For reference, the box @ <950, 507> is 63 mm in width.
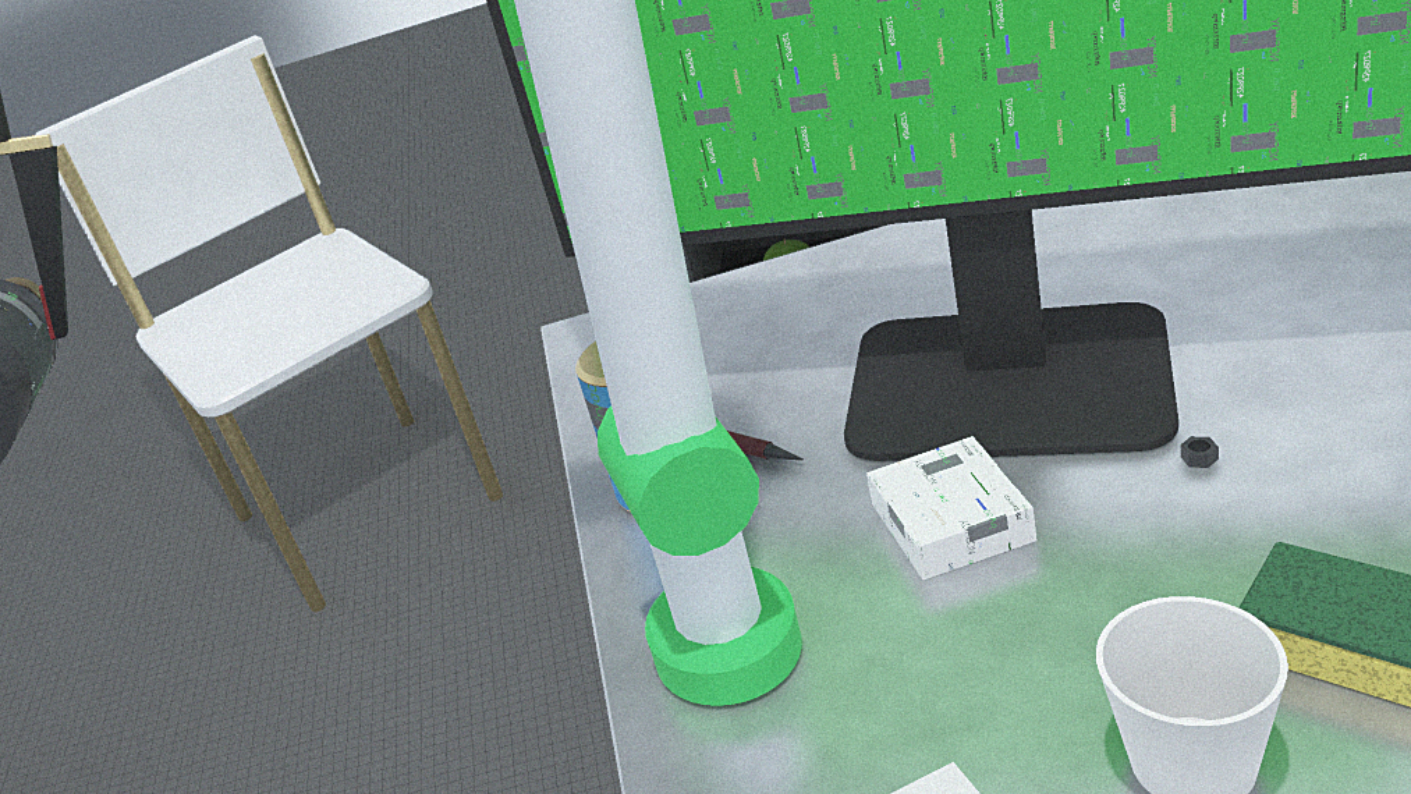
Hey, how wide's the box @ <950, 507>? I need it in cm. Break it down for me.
True size: about 6.3 cm (your figure)
There's nothing to calculate: the width is 6.3 cm.
